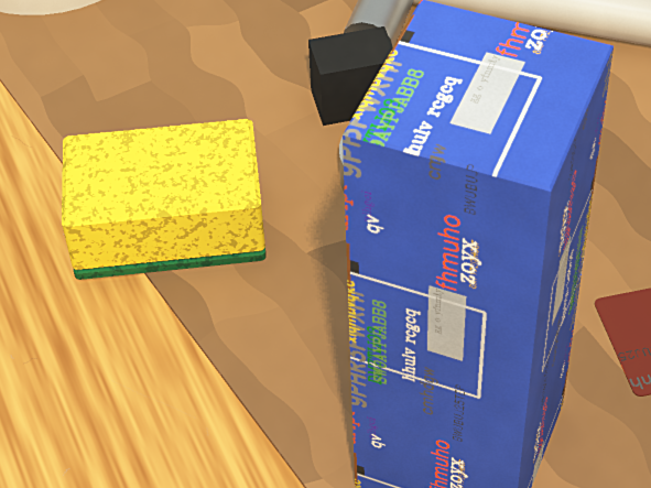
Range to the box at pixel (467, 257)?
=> About 18.5 inches.
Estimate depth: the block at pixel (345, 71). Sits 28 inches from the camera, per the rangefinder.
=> 28 inches.
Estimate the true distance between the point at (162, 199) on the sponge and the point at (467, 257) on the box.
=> About 8.6 inches.
